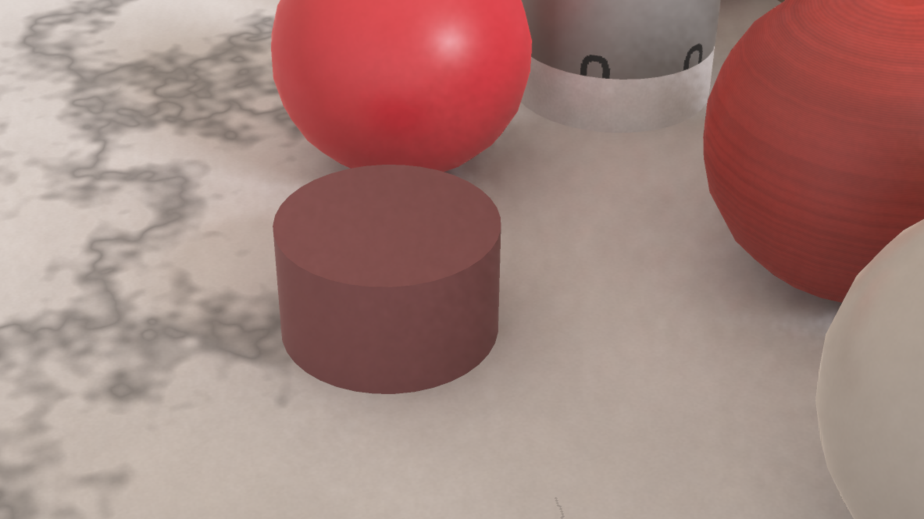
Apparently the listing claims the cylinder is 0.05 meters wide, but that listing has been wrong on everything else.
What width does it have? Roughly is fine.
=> Around 0.04 meters.
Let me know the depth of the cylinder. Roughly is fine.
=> Around 0.26 meters.
